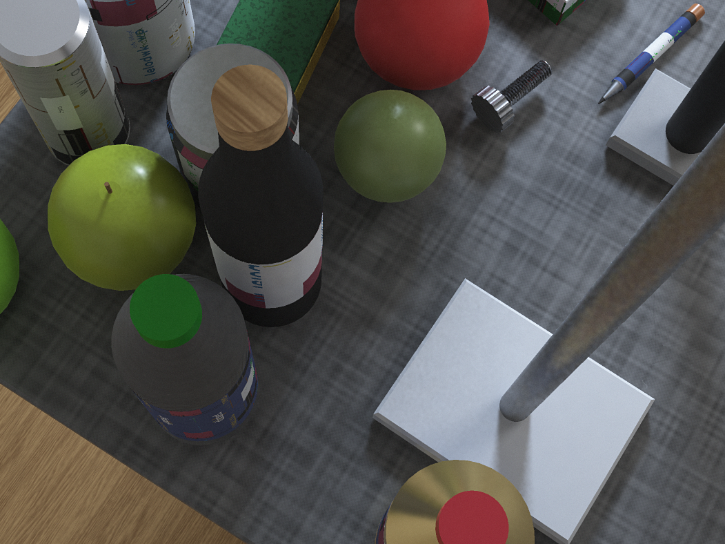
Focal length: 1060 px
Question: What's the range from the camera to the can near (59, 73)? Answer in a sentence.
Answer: The camera is separated from the can near (59, 73) by 541 millimetres.

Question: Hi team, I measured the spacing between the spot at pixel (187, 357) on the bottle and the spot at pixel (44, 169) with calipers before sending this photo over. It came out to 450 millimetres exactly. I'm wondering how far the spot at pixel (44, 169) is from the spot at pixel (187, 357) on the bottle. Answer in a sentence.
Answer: The direct distance between the spot at pixel (187, 357) on the bottle and the spot at pixel (44, 169) works out to 450 millimetres.

